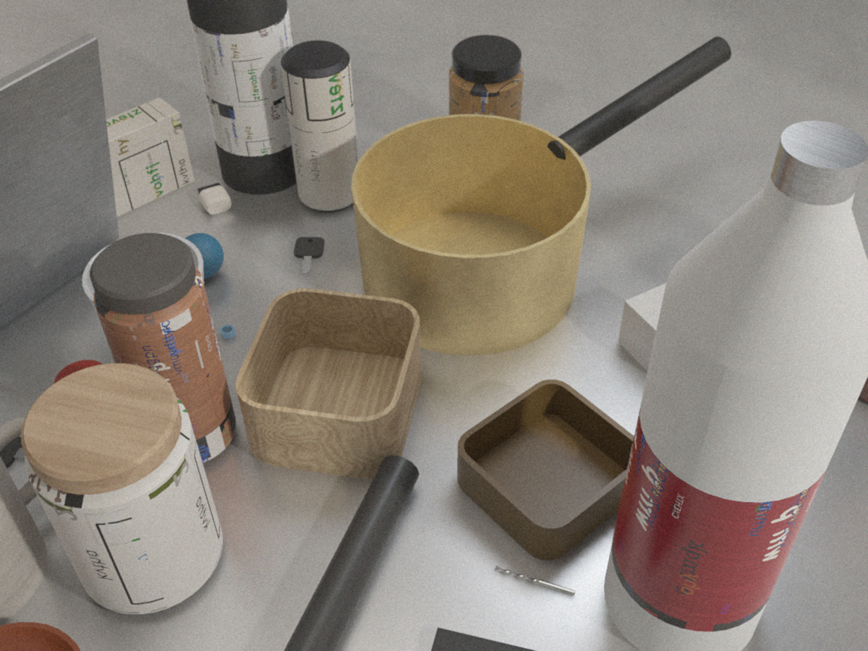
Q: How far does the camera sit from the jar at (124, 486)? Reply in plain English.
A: Seen from the camera, the jar at (124, 486) lies at a depth of 0.484 m.
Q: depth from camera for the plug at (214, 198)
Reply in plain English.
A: The plug at (214, 198) is at a depth of 0.82 m.
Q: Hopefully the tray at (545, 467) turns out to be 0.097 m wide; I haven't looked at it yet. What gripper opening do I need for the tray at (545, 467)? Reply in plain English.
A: The span of the tray at (545, 467) from edge to edge is 0.095 m.
